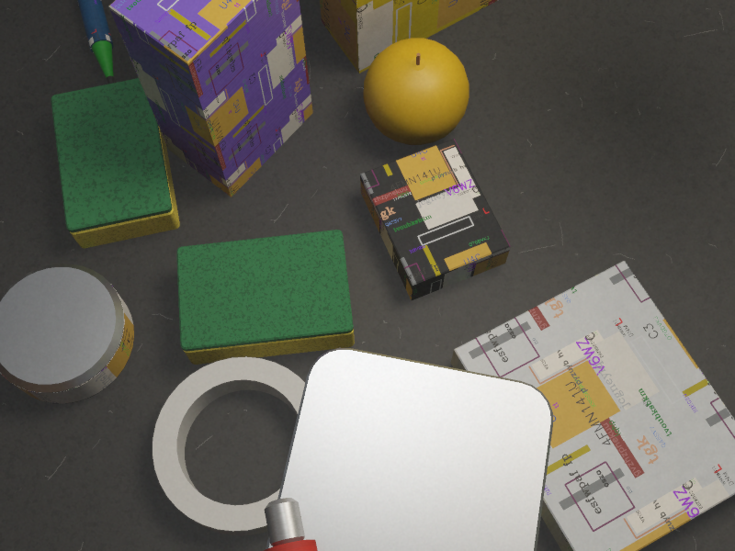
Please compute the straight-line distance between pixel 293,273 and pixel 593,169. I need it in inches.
~8.9 inches.
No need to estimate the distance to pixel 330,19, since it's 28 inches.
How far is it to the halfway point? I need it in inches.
14 inches.
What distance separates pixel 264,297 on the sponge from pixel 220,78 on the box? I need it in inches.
~5.6 inches.
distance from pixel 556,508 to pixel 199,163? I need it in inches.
~13.2 inches.
